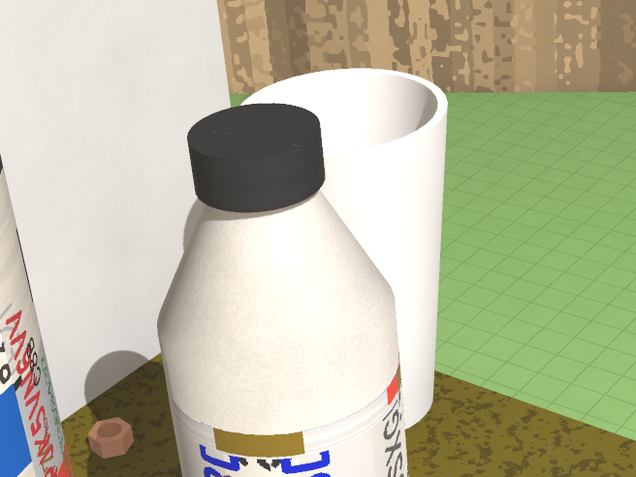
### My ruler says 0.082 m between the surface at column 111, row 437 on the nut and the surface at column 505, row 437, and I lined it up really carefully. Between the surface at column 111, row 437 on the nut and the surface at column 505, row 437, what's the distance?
0.082 m.

